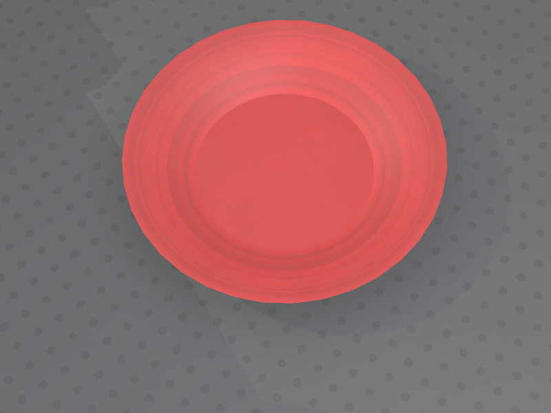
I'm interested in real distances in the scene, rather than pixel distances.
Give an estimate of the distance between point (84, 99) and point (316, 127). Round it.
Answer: 0.14 meters
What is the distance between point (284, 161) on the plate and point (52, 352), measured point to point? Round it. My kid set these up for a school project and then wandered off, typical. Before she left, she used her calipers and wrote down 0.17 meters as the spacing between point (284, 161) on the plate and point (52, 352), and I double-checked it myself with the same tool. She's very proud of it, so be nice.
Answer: 0.17 meters
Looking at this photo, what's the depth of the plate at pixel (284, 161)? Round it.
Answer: 0.63 meters
